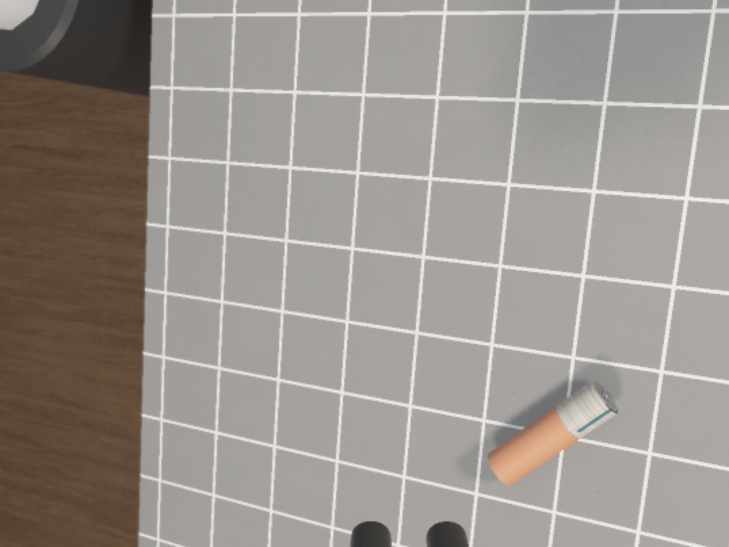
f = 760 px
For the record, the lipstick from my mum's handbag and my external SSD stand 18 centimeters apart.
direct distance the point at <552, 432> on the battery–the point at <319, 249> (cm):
12
